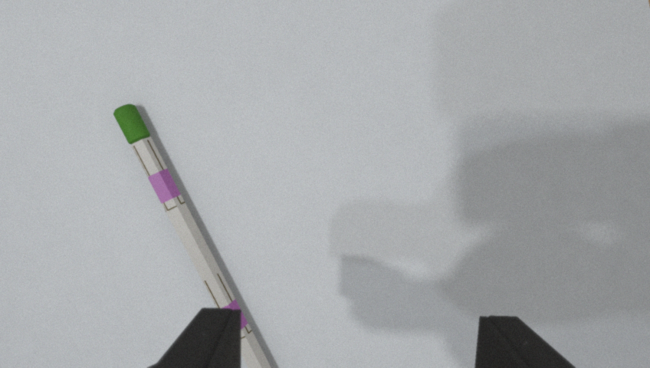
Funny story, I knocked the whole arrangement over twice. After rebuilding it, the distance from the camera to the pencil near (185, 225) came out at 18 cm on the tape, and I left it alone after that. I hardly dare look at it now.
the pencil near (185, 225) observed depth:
18 cm.
